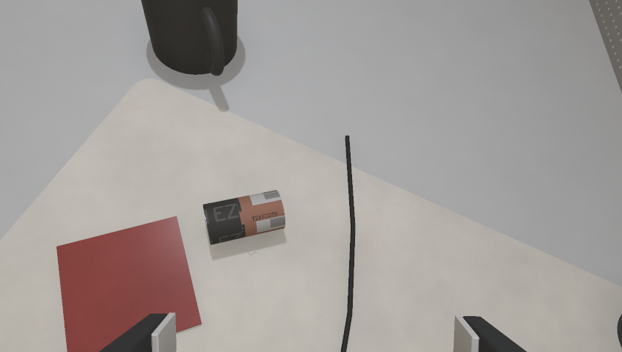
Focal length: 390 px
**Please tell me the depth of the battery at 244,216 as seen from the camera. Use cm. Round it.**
31 centimeters.

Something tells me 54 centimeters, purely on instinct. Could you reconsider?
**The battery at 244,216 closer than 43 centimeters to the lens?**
Yep.

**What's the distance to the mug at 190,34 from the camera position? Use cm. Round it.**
35 centimeters.

